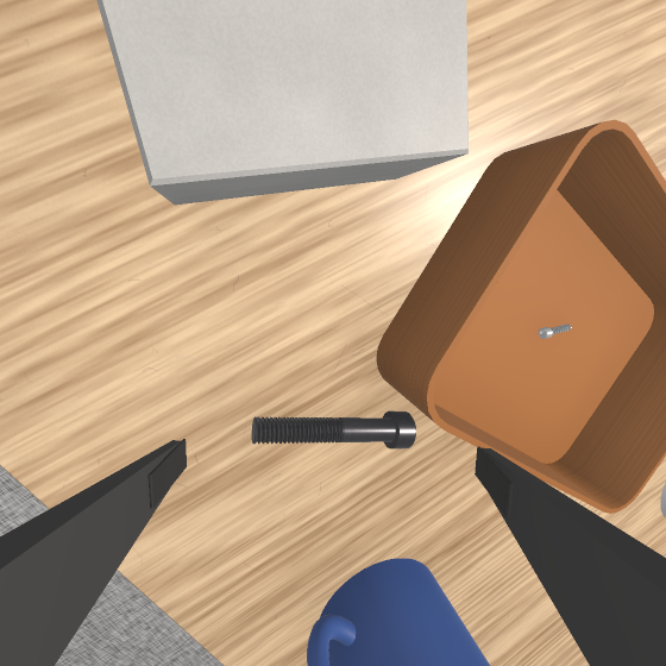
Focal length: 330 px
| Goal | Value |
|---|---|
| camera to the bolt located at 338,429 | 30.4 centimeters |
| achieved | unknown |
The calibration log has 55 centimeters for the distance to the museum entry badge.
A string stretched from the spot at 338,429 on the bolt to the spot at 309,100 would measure 12.7 centimeters.
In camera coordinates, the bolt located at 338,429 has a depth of 15.6 centimeters.
